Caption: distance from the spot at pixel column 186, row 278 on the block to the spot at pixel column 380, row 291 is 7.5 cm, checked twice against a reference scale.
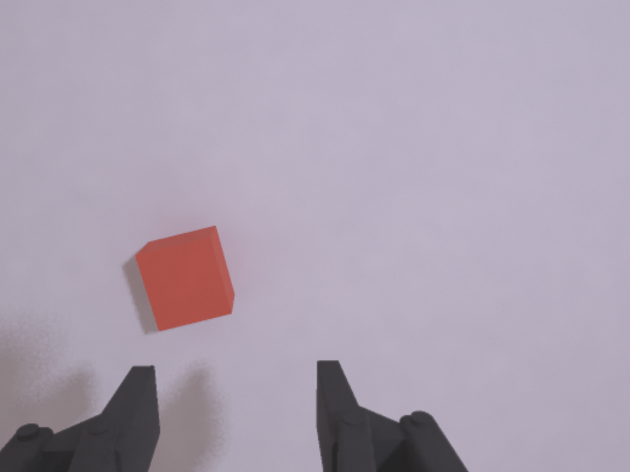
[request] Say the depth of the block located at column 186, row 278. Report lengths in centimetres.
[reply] 17.8 cm
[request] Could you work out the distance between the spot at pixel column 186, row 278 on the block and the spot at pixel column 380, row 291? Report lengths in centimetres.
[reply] 7.5 cm
